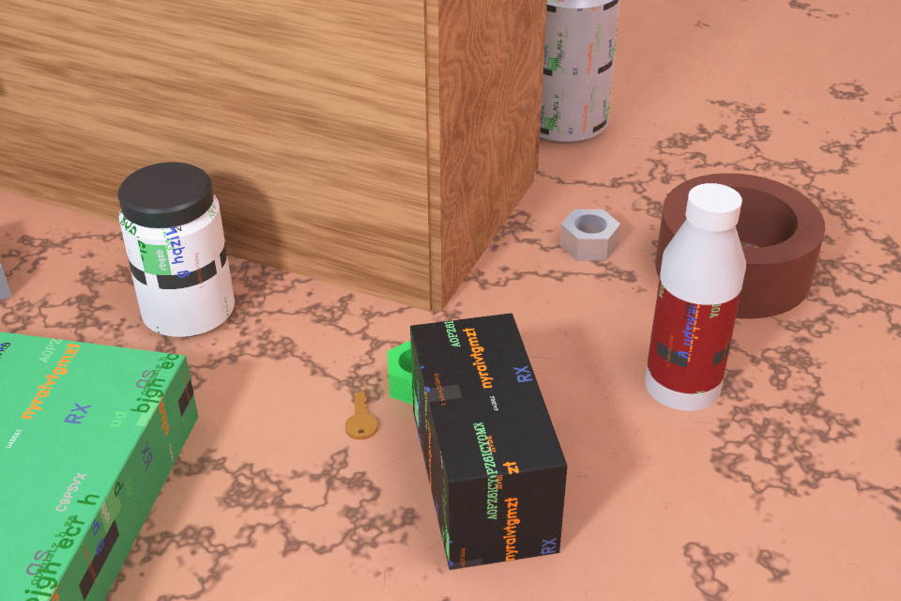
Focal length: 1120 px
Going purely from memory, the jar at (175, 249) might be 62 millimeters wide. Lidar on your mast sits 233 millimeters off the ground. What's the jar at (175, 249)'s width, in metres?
0.063 m.
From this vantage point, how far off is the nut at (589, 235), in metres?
0.826 m.
